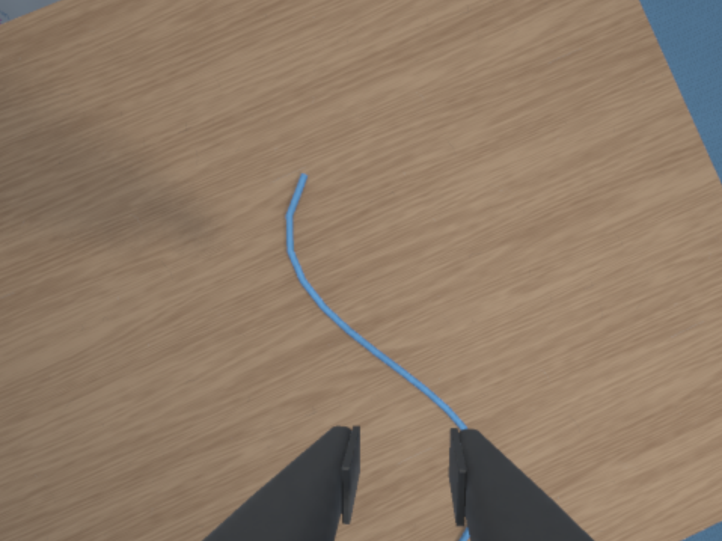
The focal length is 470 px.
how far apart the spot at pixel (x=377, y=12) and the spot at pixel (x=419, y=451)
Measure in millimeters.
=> 320
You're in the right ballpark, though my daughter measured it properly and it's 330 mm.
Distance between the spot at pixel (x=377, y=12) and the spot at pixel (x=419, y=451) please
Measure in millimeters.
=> 330
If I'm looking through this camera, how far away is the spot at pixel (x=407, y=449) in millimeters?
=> 338
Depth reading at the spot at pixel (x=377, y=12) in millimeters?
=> 368
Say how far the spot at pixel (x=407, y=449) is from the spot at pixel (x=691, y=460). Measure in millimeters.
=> 216
